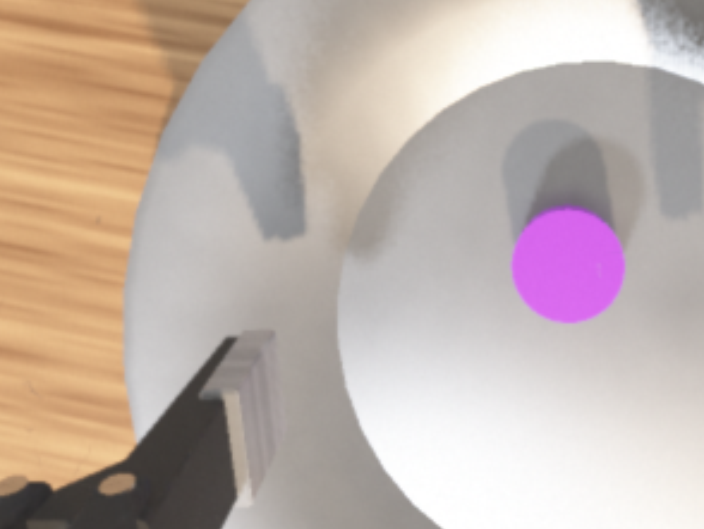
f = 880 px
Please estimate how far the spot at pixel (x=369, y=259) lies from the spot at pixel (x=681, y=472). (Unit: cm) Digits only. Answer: 9.1
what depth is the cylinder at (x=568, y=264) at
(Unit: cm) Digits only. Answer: 18.8
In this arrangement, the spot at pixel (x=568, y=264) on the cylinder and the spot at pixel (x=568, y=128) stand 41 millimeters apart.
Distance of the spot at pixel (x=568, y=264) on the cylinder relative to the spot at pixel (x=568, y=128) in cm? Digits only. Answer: 4.1
